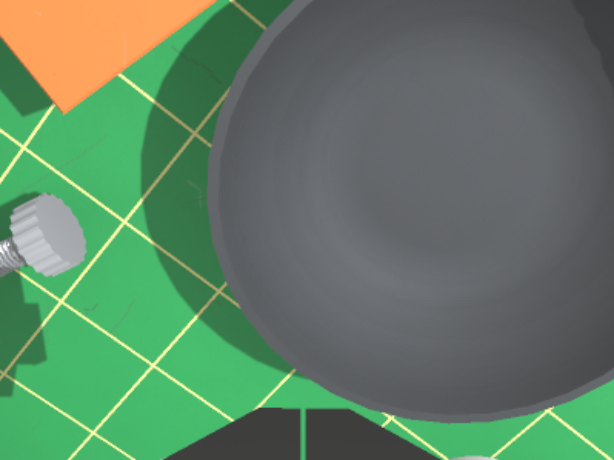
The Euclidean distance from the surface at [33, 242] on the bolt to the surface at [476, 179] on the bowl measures 0.132 m.
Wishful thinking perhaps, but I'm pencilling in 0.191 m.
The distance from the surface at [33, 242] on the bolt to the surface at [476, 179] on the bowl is 0.132 m.
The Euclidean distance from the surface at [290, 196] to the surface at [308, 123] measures 0.022 m.
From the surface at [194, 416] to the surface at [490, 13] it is 0.166 m.
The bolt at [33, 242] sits 0.222 m from the camera.
